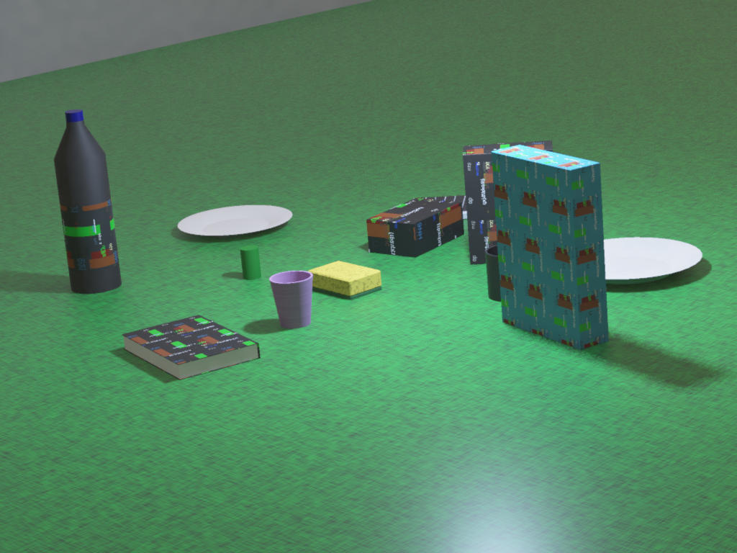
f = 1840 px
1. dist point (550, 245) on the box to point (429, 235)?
~59 centimetres
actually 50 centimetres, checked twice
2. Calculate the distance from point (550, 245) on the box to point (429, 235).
50 centimetres
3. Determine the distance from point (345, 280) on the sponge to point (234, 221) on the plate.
~51 centimetres
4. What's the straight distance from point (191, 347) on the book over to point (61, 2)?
~252 centimetres
